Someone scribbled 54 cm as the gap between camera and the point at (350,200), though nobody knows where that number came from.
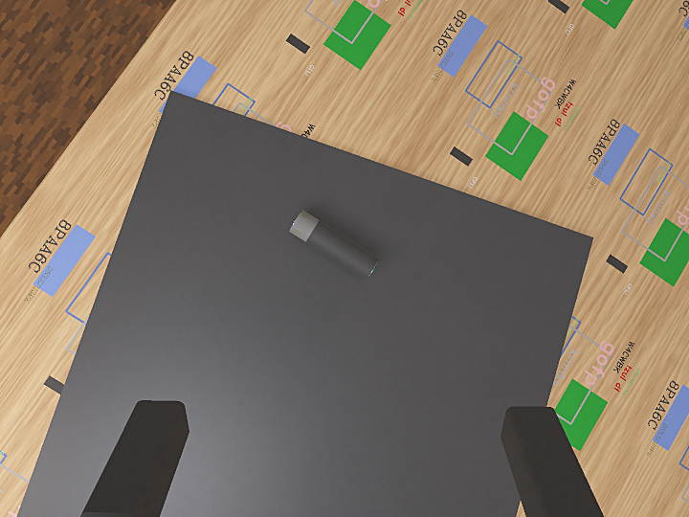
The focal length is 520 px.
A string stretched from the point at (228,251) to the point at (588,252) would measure 27.5 cm.
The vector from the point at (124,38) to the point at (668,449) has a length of 132.7 cm.
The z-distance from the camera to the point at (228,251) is 37.8 cm.
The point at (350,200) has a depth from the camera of 39 cm.
